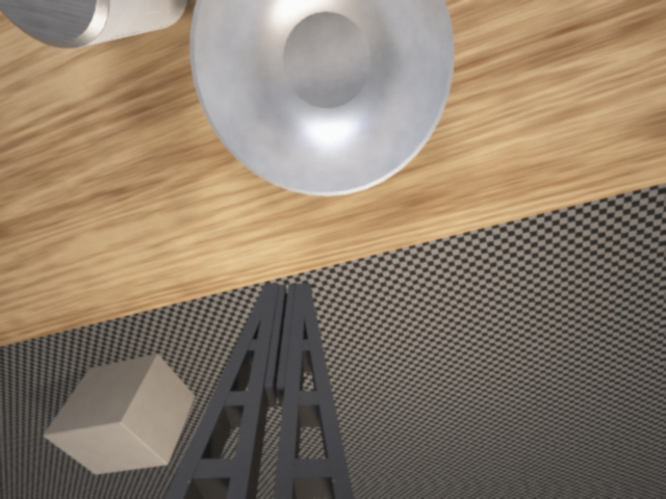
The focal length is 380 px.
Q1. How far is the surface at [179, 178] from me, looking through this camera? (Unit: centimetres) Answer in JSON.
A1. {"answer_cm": 38.3}

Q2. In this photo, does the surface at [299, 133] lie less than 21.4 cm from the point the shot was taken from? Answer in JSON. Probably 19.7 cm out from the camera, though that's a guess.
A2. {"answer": false}

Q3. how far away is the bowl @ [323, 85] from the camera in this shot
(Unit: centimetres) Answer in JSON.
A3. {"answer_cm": 32.3}

